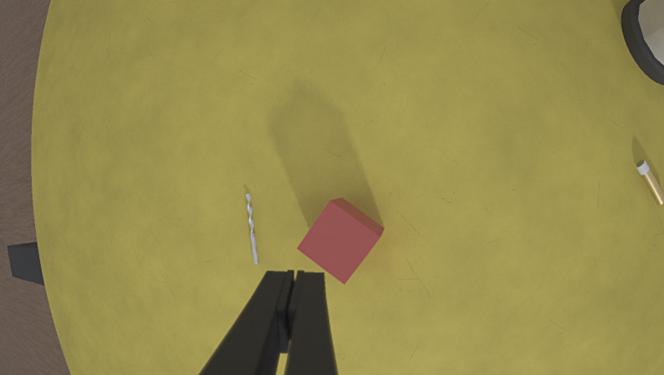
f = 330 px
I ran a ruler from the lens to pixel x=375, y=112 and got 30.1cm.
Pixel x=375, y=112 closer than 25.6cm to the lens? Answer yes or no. No
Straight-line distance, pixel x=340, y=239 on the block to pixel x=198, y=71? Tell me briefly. Straight line: 25.8cm.
